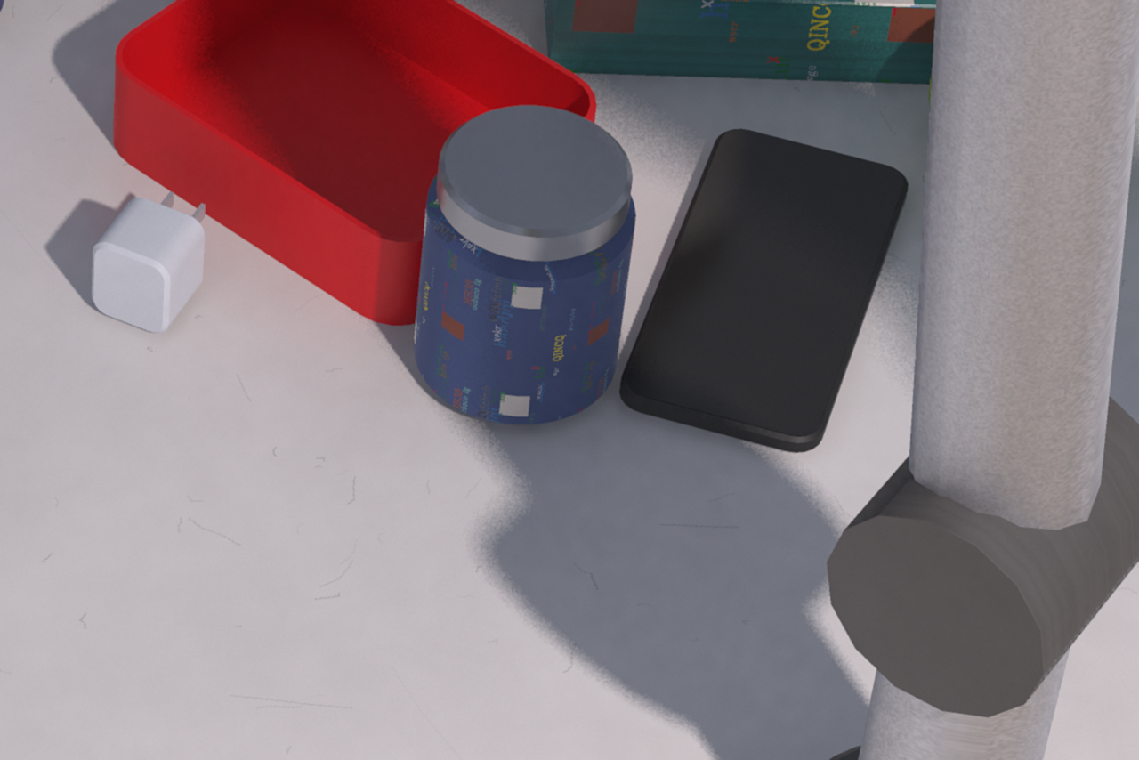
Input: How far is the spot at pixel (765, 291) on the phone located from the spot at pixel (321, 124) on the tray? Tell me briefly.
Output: 0.18 metres or so.
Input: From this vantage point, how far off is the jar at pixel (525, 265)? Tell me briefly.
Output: 1.62 metres.
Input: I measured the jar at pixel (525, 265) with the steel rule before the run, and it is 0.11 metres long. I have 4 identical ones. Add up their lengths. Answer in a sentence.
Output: That would be 0.44 metres.
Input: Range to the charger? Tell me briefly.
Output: Depth: 1.64 metres.
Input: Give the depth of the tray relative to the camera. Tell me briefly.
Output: 1.74 metres from the camera.
